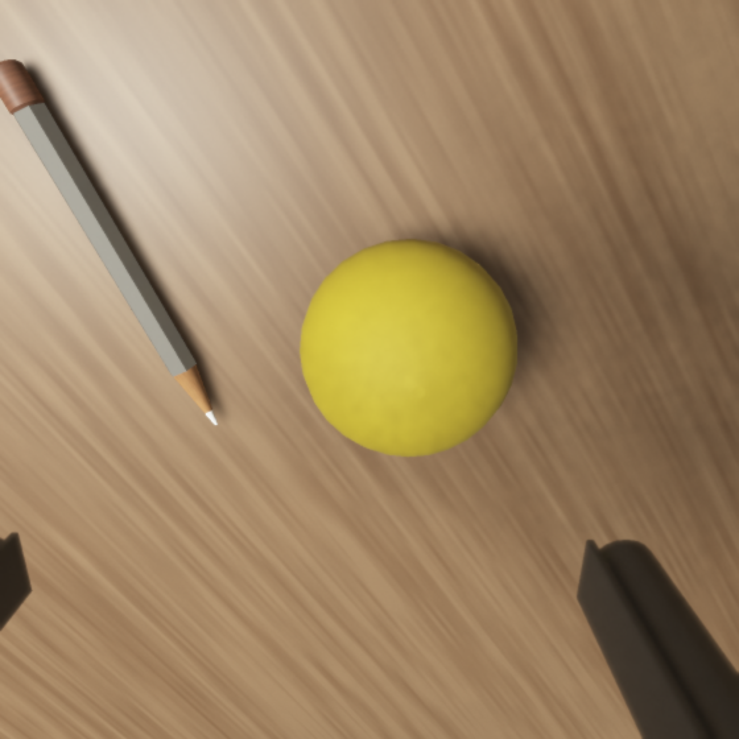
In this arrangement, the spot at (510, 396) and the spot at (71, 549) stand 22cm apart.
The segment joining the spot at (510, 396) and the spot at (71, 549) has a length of 22cm.
